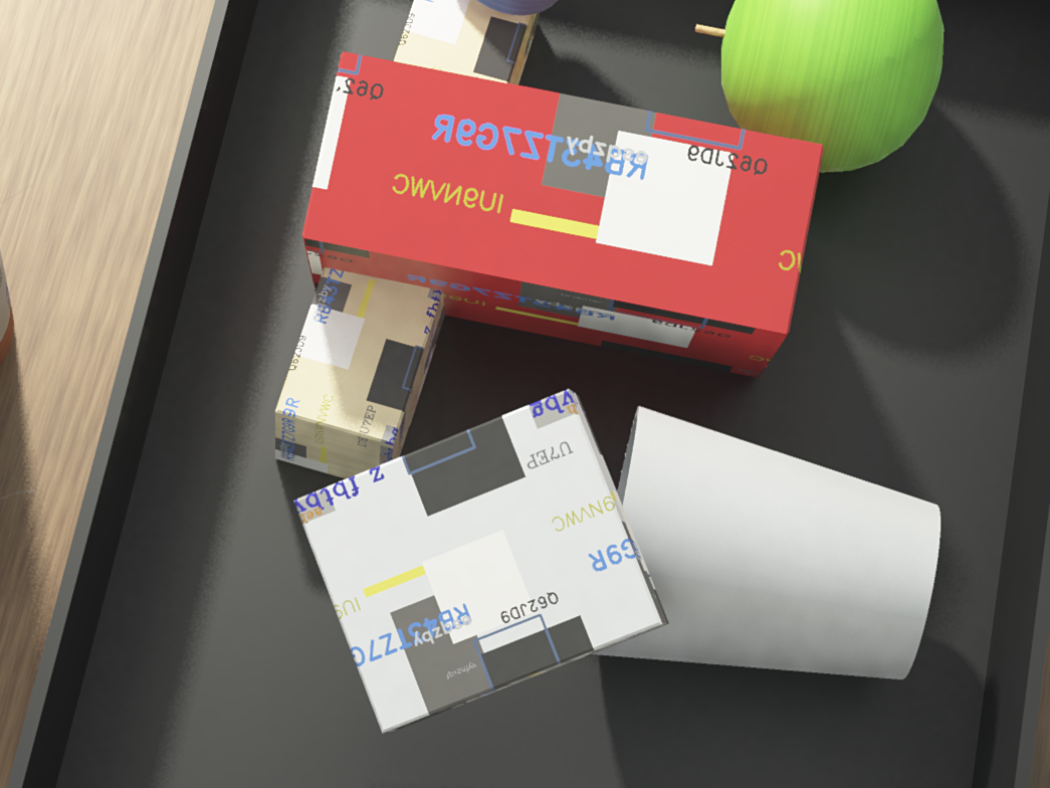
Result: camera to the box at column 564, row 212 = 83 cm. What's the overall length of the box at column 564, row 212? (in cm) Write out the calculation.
Distance from the camera = 83.0 cm, as given
Edges: (317, 168), (801, 263)
Span in the image = sqrt((801 - 317)**2 + (263 - 168)**2) = 493 px
Focal length ~ 2950 px
Actual span = distance from the camera * span in the image / focal length = 83.0 * 493 / 2950 = 13.9 cm
